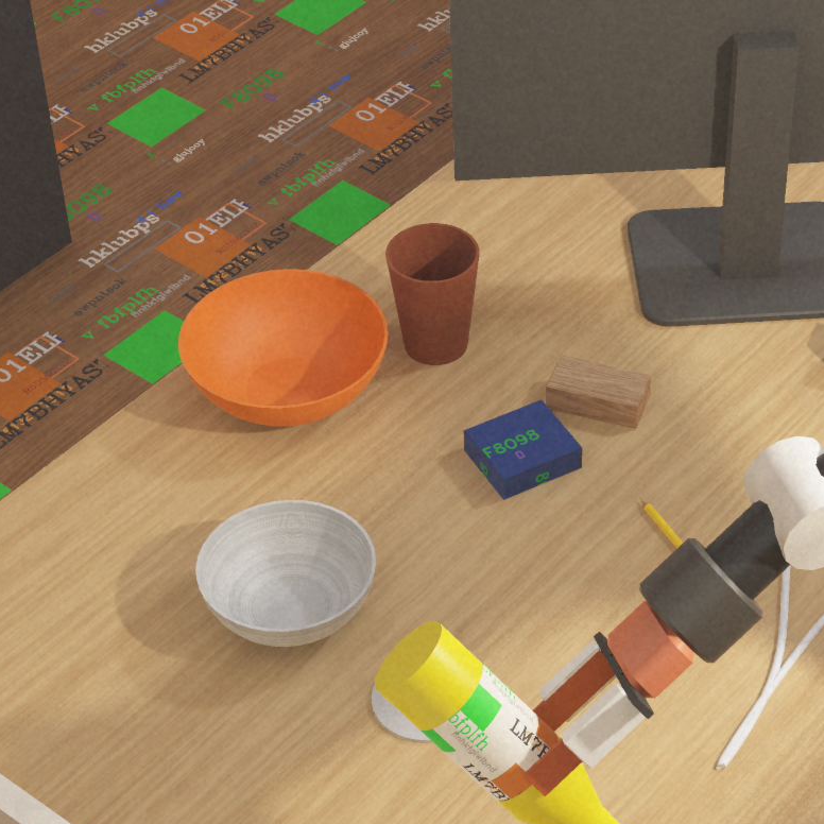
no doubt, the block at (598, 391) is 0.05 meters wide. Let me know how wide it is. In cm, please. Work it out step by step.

Actual span = 5.0 cm, as given
No estimate is needed, so the answer is 5.0 cm.
